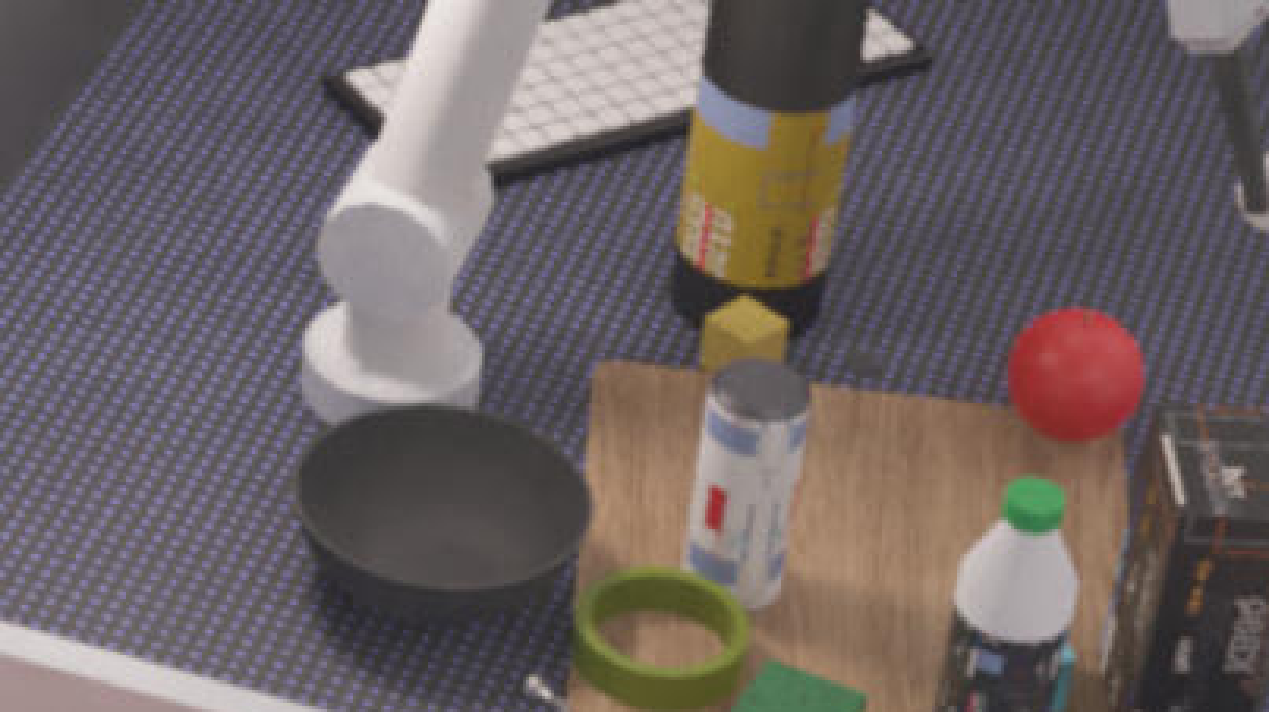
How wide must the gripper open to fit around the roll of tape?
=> 0.09 m.
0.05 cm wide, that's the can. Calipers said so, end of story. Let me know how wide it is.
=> It looks closer to 0.05 m, so I'd double-check that 0.05 cm.
